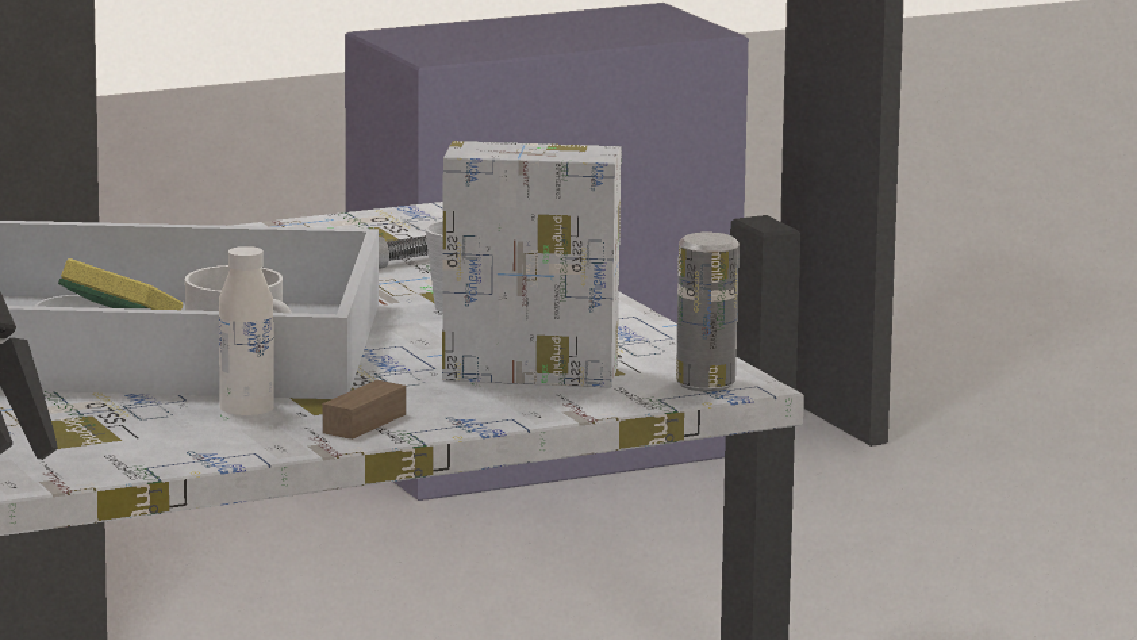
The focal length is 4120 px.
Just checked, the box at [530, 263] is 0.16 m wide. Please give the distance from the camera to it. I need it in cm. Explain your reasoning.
Physical span = 16.0 cm (as stated)
Edge pixels: (442, 262), (618, 265)
Span in pixels = sqrt((618 - 442)**2 + (265 - 262)**2) = 176 px
Distance = focal length * physical span / span in pixels = 4120 * 16.0 / 176 = 374.5 cm
